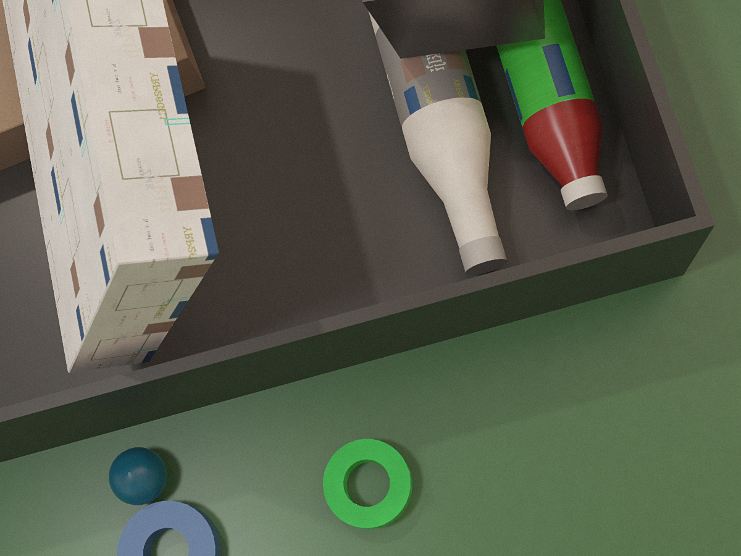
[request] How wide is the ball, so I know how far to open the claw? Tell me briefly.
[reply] That'd be about 3.9 centimeters.
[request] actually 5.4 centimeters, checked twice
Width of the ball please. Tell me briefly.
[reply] The stated value is 5.4 centimeters.
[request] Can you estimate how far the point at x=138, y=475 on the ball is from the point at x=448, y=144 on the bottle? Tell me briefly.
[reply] 43.4 centimeters
